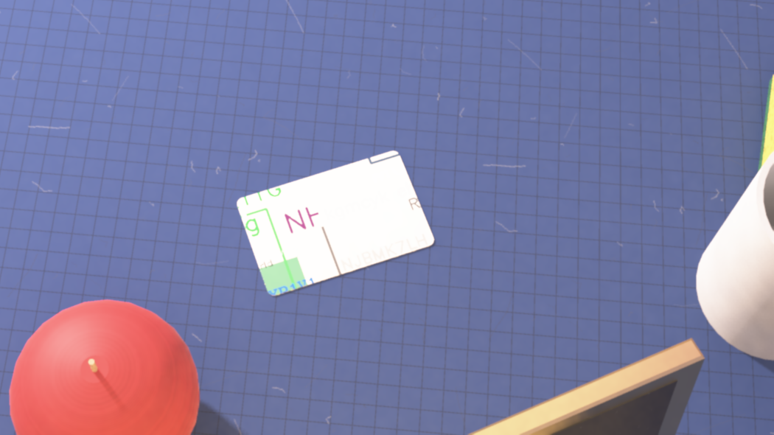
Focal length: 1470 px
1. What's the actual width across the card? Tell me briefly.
About 5.3 cm.
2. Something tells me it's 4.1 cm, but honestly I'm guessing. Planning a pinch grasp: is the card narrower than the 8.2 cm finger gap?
Yep.
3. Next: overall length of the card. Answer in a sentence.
That's around 8.5 cm.
